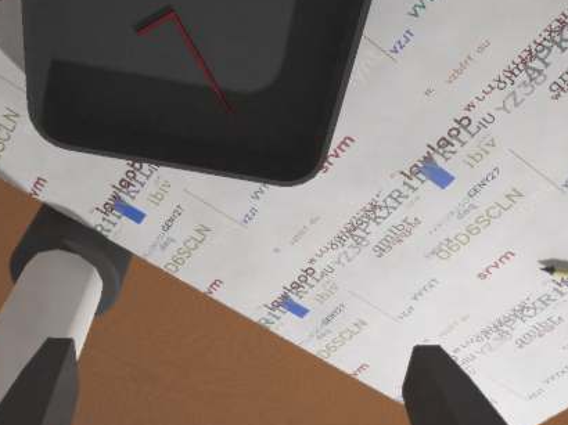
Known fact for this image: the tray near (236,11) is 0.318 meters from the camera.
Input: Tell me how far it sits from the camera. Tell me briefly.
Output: 0.318 meters from the camera.
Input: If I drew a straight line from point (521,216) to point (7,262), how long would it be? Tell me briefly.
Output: I get 1.022 meters.
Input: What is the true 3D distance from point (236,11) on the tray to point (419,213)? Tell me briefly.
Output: Straight line: 0.171 meters.
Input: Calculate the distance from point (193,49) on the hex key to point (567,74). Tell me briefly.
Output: Straight line: 0.203 meters.
